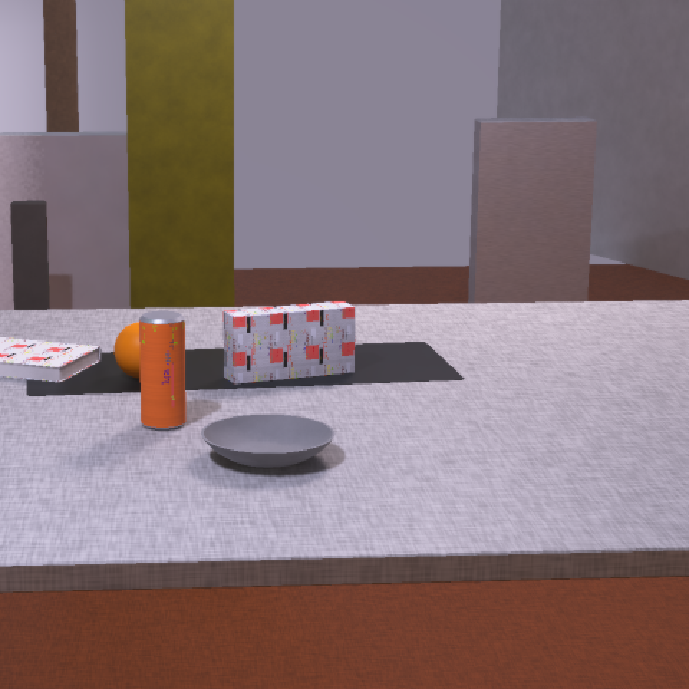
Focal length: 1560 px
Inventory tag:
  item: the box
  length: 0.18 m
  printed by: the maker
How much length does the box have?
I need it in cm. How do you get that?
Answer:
Physical size = 18.0 cm (as stated)
Answer: 18.0 cm
